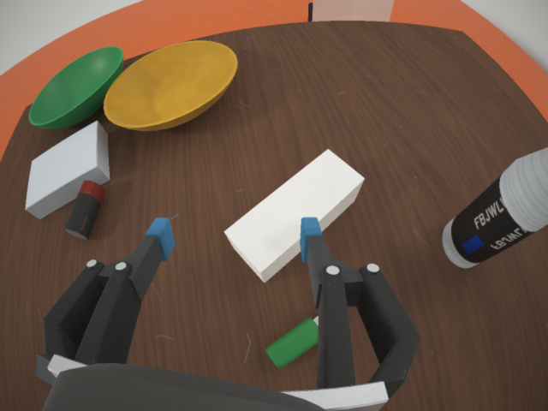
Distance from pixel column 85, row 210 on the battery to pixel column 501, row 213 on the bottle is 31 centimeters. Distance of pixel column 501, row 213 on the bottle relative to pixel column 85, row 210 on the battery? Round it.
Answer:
31 centimeters.
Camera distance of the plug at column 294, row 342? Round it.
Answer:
15 centimeters.
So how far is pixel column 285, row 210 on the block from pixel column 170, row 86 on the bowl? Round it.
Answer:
23 centimeters.
